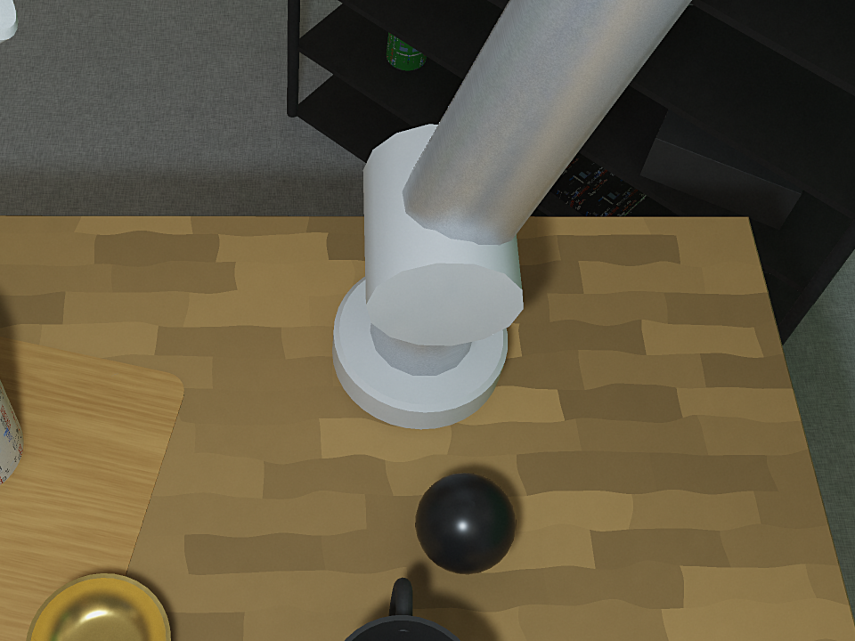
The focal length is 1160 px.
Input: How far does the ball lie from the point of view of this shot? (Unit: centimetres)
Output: ~74 centimeters
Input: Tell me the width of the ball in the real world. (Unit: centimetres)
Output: ~6 centimeters
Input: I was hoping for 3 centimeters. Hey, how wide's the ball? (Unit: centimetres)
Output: ~6 centimeters
